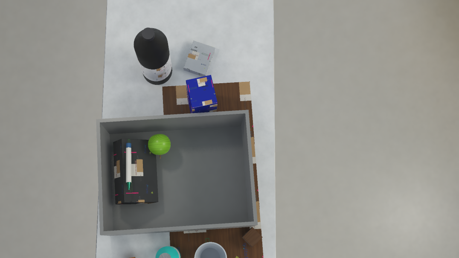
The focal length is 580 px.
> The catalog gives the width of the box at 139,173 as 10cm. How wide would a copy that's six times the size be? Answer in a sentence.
That would be 60cm.
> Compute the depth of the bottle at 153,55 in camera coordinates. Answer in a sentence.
That's 127cm.
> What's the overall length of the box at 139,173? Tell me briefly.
15cm.
